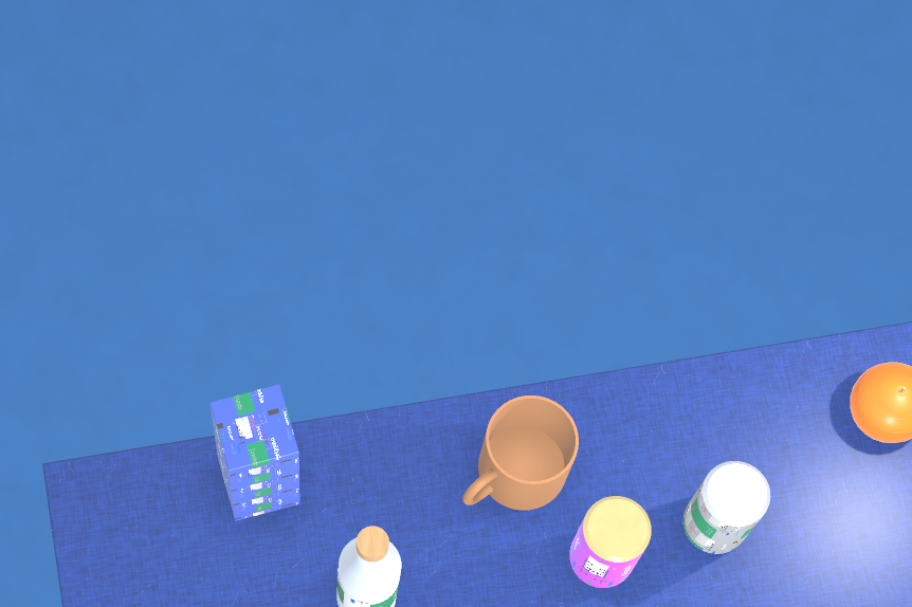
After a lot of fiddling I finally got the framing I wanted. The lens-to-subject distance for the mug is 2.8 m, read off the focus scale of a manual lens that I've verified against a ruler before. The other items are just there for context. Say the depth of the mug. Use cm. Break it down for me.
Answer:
Distance = 280.0 cm (given)
Answer: 280.0 cm
